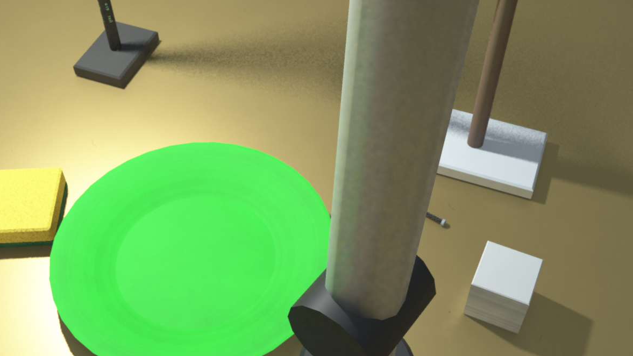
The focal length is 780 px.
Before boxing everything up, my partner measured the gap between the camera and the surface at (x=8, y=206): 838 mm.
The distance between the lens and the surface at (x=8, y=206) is 838 mm.
